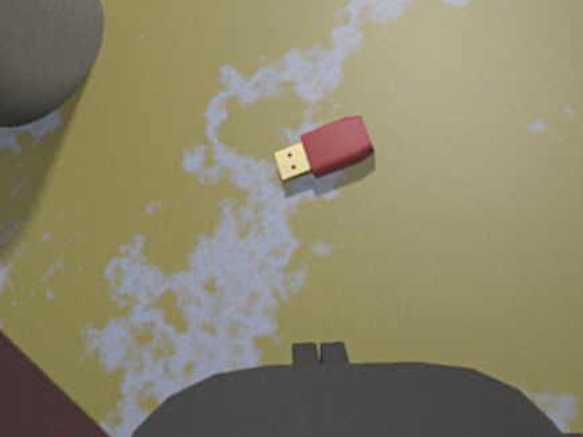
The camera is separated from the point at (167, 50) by 10 in.
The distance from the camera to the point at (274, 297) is 8 in.
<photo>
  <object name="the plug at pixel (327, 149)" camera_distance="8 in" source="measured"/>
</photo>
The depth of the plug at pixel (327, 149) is 8 in.
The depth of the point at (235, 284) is 8 in.
